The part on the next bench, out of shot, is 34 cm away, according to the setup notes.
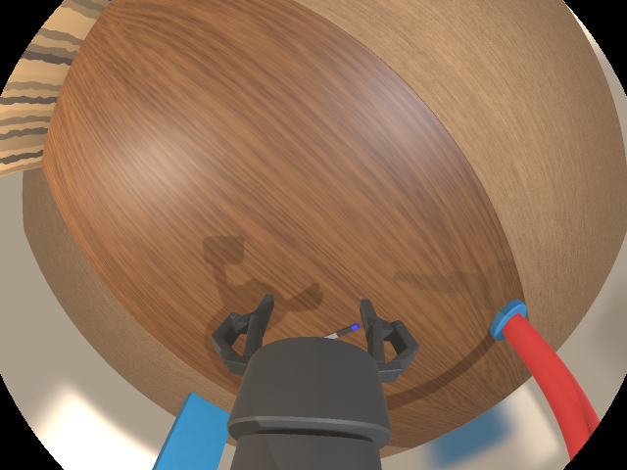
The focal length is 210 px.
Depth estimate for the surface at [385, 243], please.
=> The camera is 23.9 cm from the surface at [385, 243].
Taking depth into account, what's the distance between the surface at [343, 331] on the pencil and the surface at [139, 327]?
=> Estimated: 221 cm.
